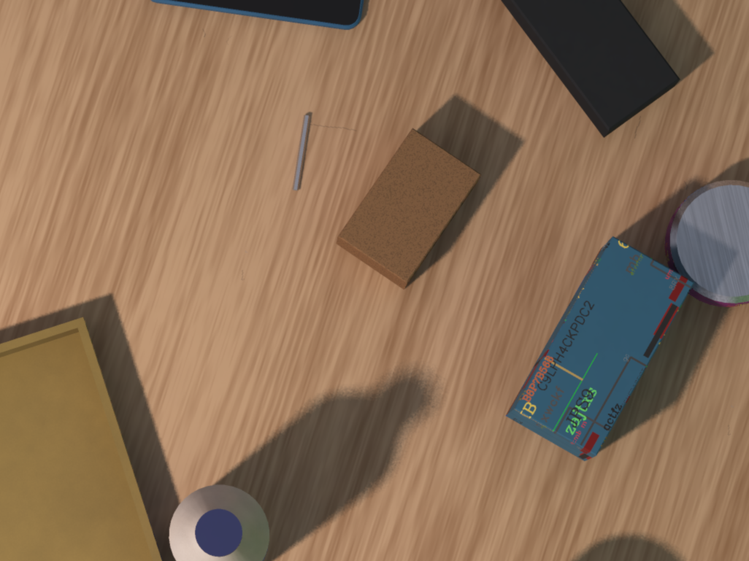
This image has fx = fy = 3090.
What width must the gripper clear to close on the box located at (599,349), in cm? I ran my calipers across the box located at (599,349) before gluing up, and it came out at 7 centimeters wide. 7
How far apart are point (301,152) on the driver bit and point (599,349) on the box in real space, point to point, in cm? 27
